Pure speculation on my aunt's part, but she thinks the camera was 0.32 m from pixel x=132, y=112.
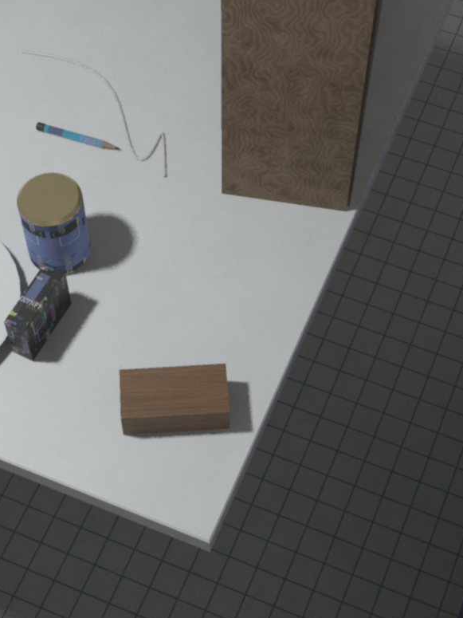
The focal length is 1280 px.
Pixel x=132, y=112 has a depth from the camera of 1.64 m.
